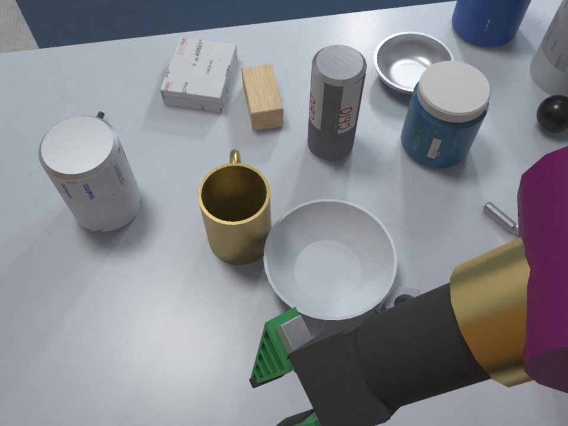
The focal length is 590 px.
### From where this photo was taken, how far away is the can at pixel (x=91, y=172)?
0.537 m

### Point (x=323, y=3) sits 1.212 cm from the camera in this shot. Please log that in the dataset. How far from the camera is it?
It looks closer to 1.212 m, so I'd double-check that 1.212 cm.

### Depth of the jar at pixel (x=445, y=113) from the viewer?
0.587 m

